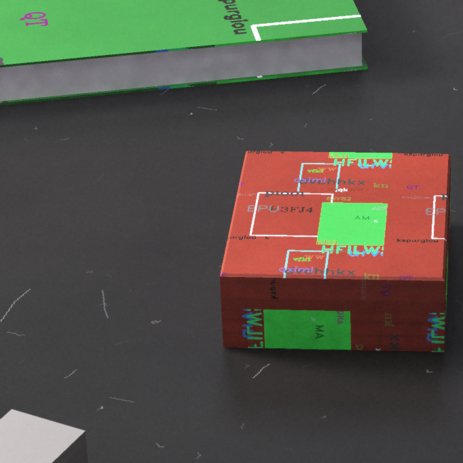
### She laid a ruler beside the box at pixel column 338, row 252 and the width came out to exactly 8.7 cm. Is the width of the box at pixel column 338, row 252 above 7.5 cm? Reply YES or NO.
YES

